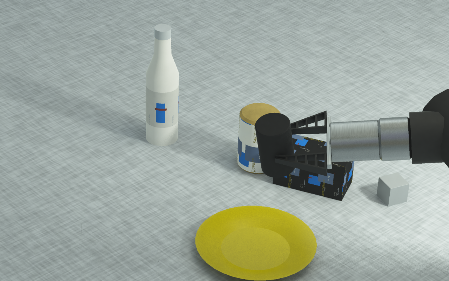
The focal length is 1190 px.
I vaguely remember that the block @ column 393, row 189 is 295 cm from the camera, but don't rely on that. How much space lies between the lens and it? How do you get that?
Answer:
Physical span ≈ 6.0 cm
Edge pixels: (376, 193), (409, 185)
Span in pixels = √((409 - 376)² + (193 - 185)²) = 34 px
Distance = focal length · physical span / span in pixels = 1190 · 6.0 / 34 = 210.0 cm
